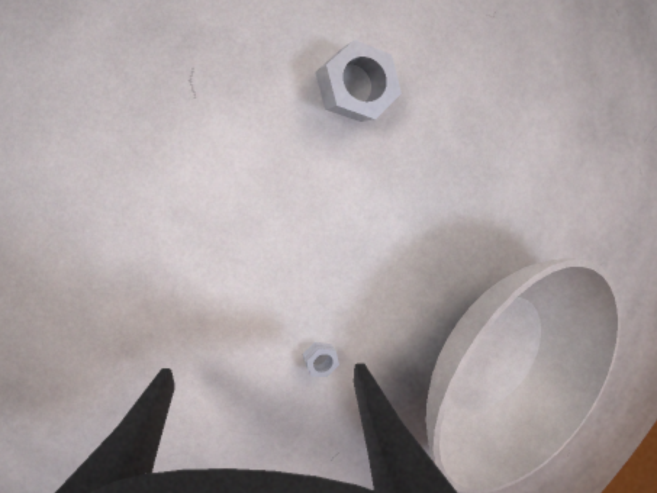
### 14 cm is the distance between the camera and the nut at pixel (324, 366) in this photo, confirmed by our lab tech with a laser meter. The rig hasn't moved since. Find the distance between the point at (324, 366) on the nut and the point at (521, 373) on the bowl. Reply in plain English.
As the crow flies, the point at (324, 366) on the nut to the point at (521, 373) on the bowl is 10.2 cm.

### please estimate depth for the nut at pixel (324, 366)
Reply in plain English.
The z-distance from the camera to the nut at pixel (324, 366) is 14 cm.

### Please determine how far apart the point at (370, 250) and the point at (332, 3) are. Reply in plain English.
Straight-line distance, the point at (370, 250) to the point at (332, 3): 8.4 cm.

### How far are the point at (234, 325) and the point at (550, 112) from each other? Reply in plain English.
Straight-line distance, the point at (234, 325) to the point at (550, 112): 15.4 cm.

